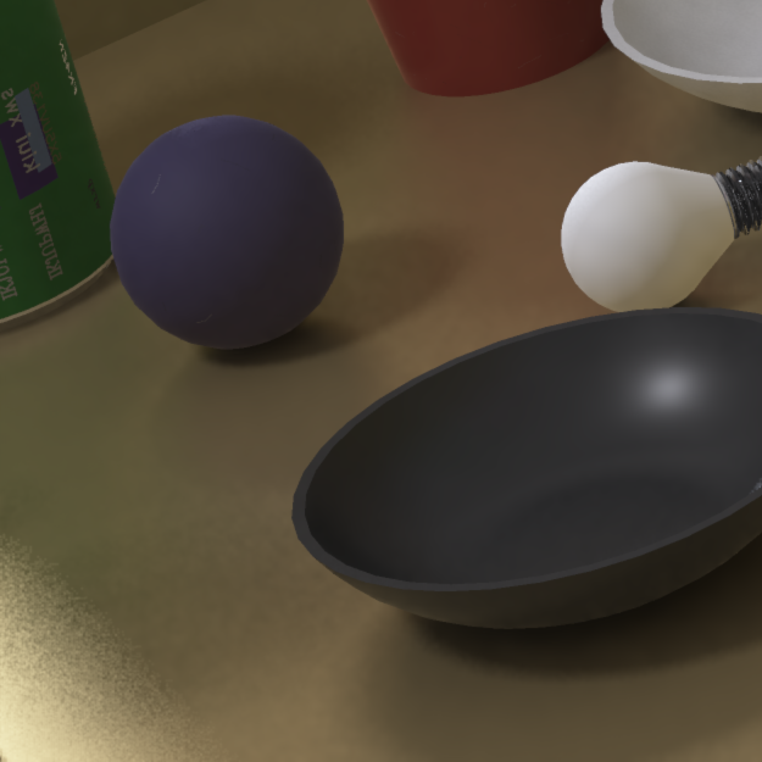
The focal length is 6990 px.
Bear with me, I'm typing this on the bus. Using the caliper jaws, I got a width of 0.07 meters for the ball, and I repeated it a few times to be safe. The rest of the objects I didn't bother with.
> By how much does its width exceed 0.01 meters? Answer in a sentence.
Going by the figure you gave, it's 0.06 meters.
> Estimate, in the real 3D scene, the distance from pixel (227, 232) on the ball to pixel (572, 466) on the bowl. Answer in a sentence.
The distance from pixel (227, 232) on the ball to pixel (572, 466) on the bowl is 0.16 meters.
